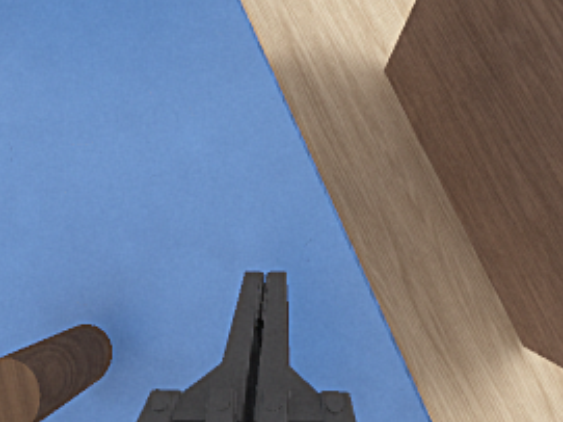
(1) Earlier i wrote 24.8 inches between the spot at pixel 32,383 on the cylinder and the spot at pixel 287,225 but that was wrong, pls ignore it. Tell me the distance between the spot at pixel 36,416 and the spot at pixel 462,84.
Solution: ~29.7 inches
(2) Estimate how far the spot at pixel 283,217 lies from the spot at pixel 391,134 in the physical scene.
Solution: ~36 inches
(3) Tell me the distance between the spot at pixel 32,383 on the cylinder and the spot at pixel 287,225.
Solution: ~4.9 inches
